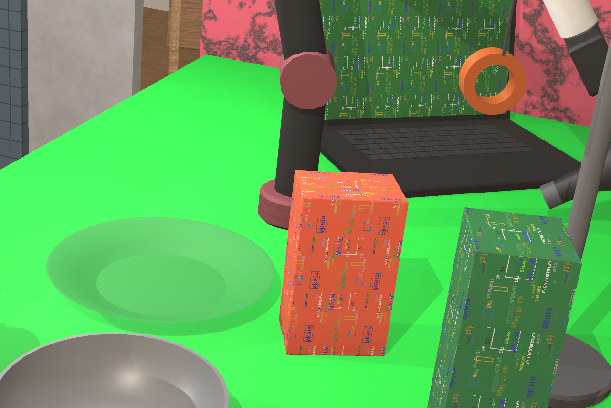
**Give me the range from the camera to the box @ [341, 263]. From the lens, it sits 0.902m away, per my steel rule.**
0.902m.

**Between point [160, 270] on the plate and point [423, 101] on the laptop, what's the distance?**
0.673m.

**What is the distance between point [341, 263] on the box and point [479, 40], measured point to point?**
0.81m.

